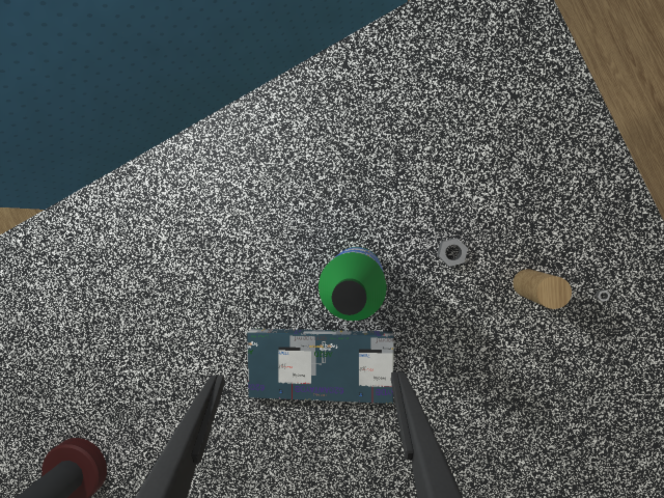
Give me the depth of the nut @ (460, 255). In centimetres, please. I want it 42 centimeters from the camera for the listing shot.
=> Around 47.7 centimeters
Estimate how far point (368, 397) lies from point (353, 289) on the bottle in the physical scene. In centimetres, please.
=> Around 23.6 centimeters
